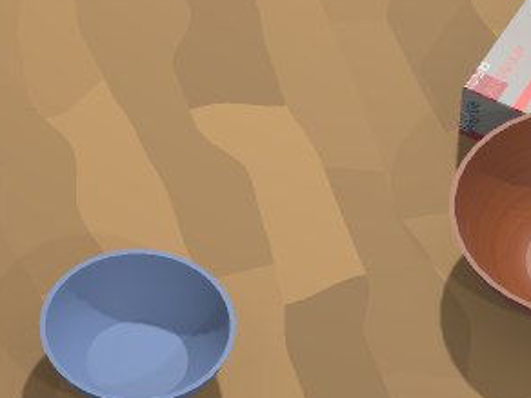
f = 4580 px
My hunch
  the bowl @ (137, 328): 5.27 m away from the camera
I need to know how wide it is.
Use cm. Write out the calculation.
Distance from the camera ≈ 246.7 cm
Endpoints: (75, 389), (197, 267)
Span in pixels = √((197 - 75)² + (389 - 267)²) = 173 px
Real span = distance from the camera · span in pixels / focal length = 246.7 · 173 / 4580 = 9.3 cm
